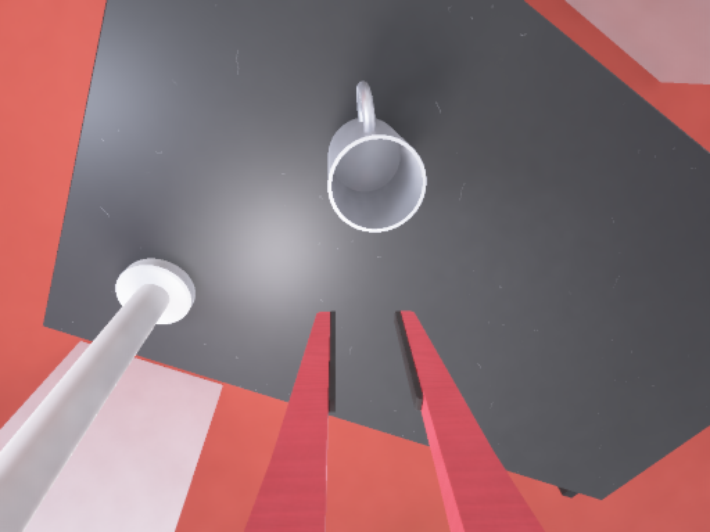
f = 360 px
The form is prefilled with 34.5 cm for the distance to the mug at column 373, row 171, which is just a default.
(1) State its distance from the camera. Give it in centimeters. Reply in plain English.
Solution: It's 41.1 cm away.
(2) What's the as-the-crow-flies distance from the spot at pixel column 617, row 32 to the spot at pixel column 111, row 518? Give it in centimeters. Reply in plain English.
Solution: Straight line: 202.2 cm.
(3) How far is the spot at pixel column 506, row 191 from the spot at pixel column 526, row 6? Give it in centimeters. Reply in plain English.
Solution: Approximately 18.5 cm.
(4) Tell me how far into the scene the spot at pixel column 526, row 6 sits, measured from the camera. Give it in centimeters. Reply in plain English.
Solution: It's 34.7 cm away.
